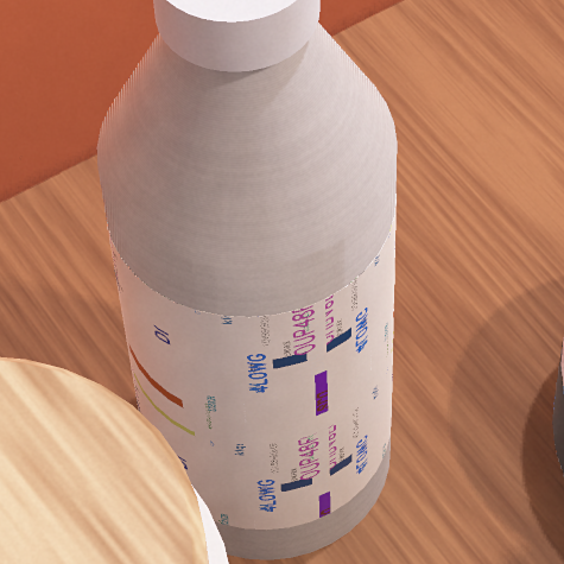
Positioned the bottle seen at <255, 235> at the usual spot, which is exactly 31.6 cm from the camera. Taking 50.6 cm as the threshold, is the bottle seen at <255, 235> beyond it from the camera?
no
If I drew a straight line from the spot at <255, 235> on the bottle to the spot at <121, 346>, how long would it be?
12.1 cm
